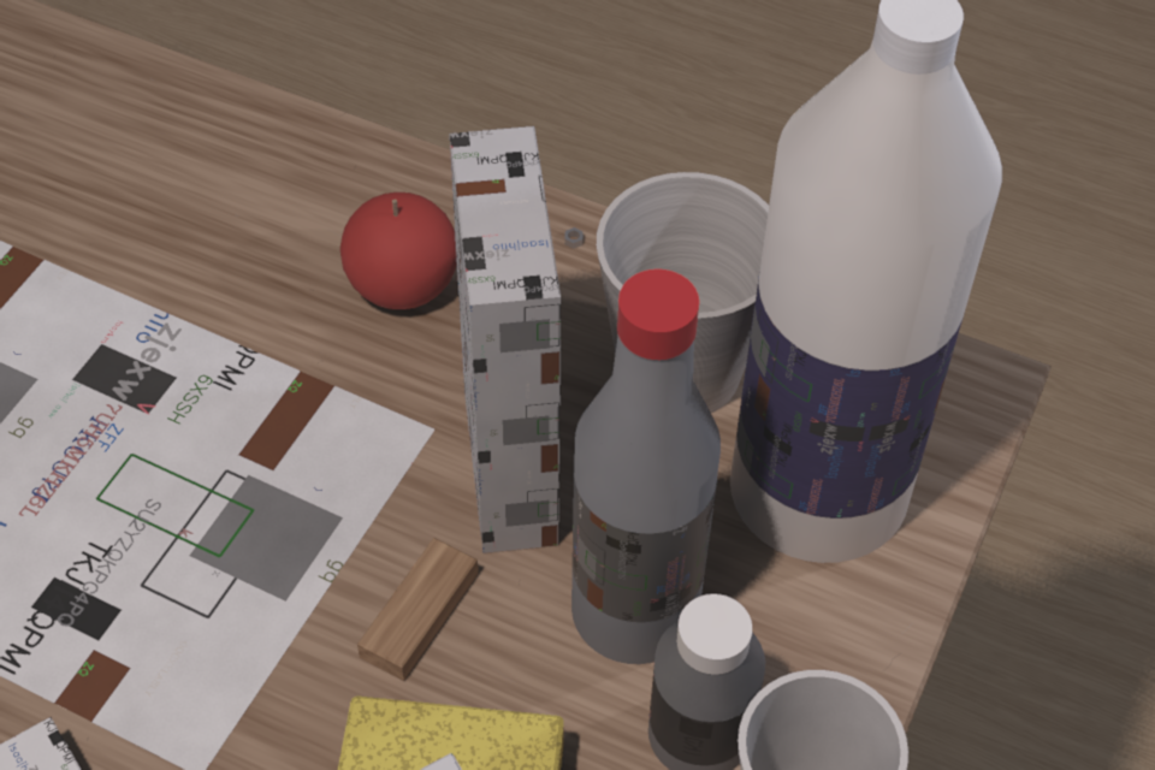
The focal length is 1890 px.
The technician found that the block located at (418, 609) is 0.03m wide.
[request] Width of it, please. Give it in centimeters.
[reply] 3 cm.
